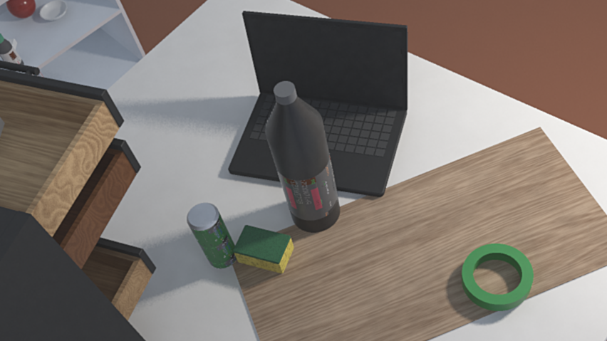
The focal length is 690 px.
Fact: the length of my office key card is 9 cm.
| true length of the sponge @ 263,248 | 9 cm |
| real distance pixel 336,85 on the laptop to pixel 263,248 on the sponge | 37 cm |
